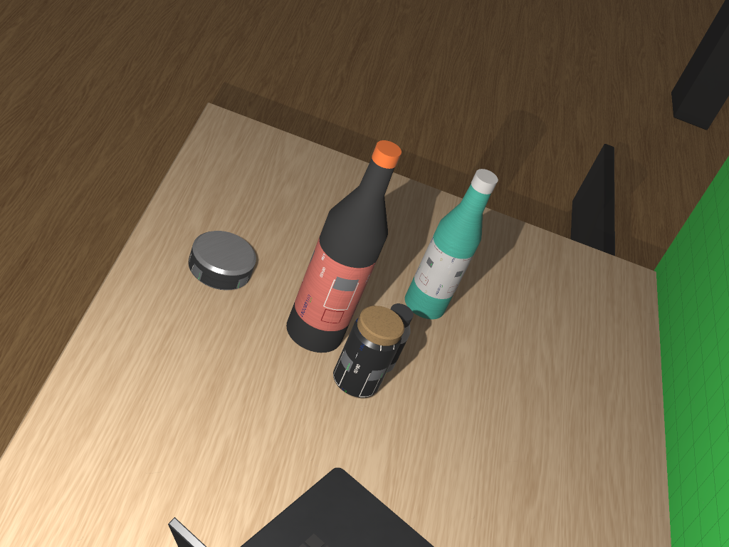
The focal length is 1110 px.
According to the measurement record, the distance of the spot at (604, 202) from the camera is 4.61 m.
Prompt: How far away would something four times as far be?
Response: 18.44 m

